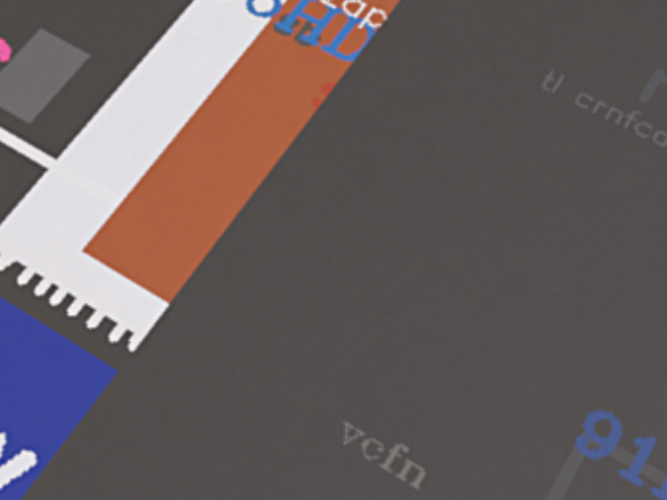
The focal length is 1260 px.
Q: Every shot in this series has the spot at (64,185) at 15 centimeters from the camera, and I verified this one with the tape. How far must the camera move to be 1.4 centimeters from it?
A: Going by the figure you gave, it's 13.6 centimeters.
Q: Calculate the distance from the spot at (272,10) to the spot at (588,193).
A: Straight line: 4.7 centimeters.
